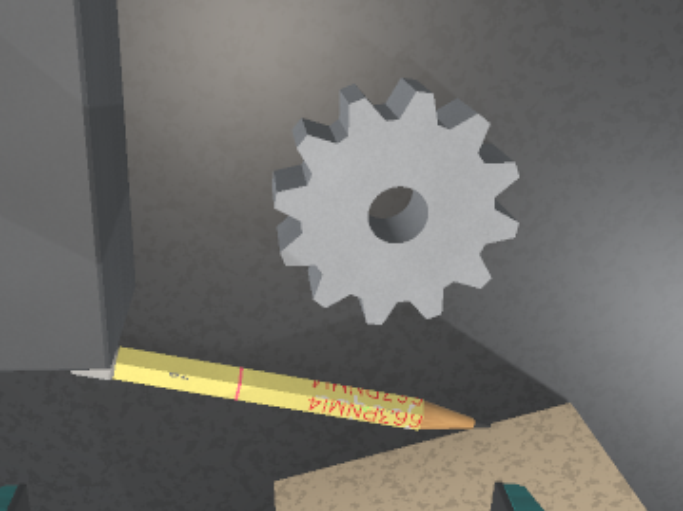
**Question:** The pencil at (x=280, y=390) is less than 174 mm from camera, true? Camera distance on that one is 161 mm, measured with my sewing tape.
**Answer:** Yes

